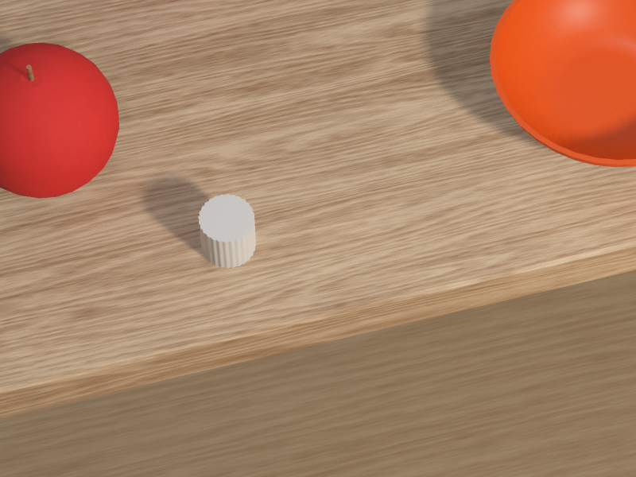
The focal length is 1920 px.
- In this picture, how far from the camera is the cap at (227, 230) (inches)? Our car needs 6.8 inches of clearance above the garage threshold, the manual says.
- 37.1 inches
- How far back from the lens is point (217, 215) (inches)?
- 37.3 inches
